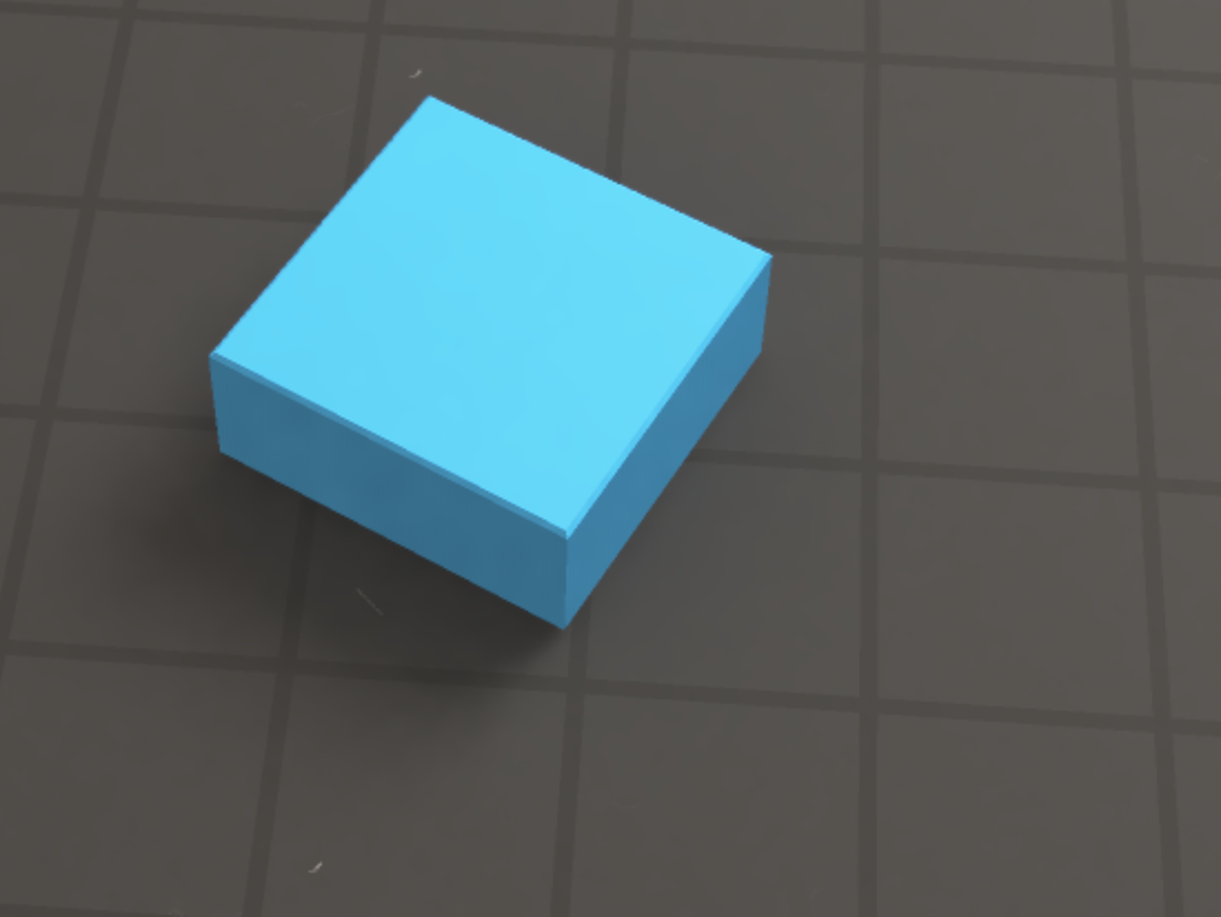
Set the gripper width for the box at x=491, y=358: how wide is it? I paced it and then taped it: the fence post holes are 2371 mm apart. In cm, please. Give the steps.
Distance ≈ 48.5 cm
Edge pixels: (299, 251), (687, 452)
Size in the image = √((687 - 299)² + (452 - 251)²) = 437 px
Focal length ≈ 3050 px
True size = distance · size in the image / focal length = 48.5 · 437 / 3050 = 6.9 cm
